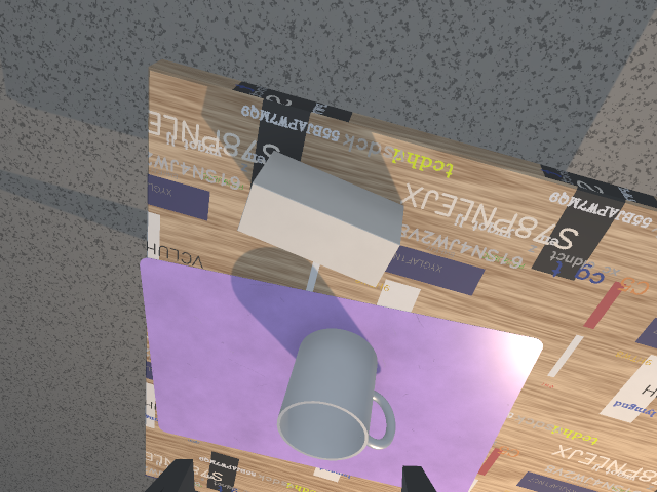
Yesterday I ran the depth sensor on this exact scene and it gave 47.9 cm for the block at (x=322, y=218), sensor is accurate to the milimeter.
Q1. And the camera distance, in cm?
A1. 47.9 cm

